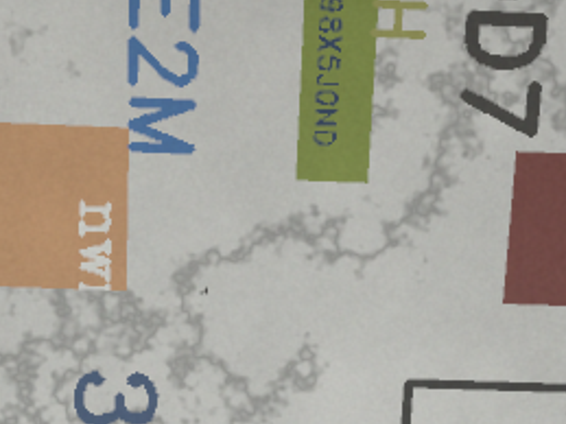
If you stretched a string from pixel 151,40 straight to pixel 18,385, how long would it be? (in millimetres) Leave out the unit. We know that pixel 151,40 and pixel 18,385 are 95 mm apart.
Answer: 95
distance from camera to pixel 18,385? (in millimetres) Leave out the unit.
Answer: 255
